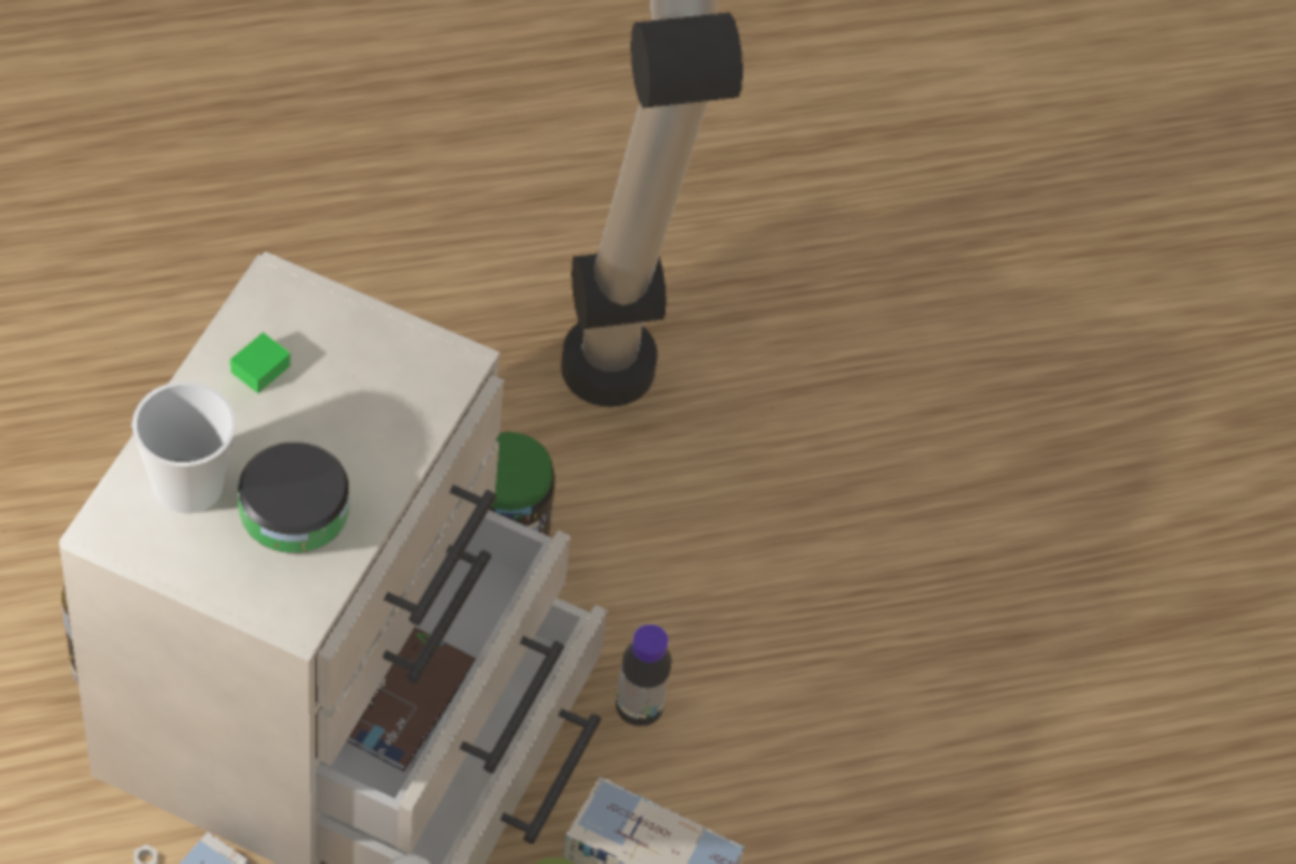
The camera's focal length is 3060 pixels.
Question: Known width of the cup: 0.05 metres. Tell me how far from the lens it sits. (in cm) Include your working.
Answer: True span = 5.0 cm (as stated)
Edge pixels: (139, 447), (229, 447)
Span in pixels = 229 − 139 = 90 px
Depth = focal length × true span ÷ span in pixels = 3060 × 5.0 ÷ 90 = 170.0 cm
